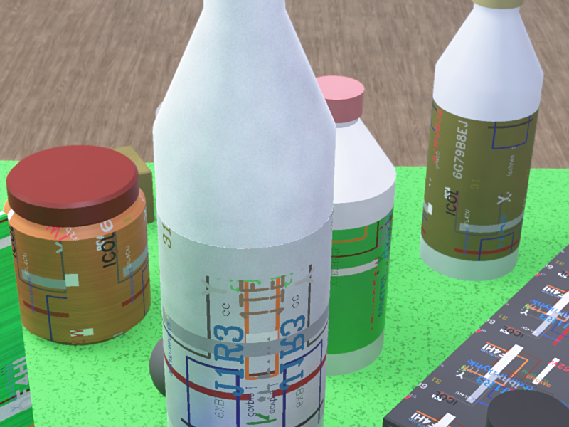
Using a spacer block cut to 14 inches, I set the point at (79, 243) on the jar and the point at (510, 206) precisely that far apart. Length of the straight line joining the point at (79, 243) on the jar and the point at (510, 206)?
14 inches
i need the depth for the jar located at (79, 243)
31.8 inches
